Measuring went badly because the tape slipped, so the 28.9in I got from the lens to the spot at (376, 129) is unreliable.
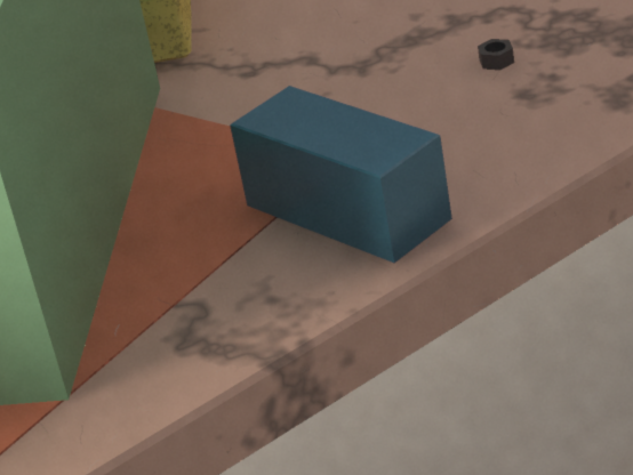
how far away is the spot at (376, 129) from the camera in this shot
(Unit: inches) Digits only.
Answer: 24.9
